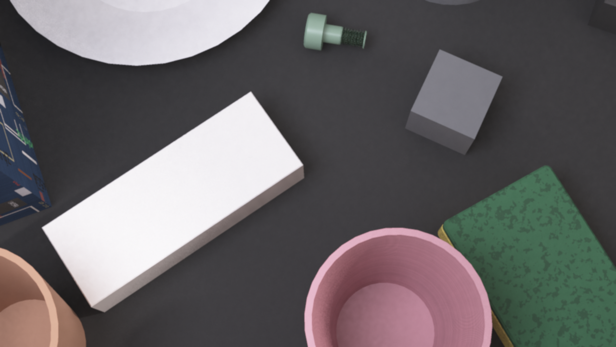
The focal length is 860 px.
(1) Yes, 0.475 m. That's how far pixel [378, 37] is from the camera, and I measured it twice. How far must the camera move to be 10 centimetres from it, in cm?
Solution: 37.5
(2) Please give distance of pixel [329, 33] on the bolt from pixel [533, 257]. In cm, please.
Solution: 15.7
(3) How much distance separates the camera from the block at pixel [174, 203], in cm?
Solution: 42.5
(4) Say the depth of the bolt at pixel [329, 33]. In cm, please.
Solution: 46.1
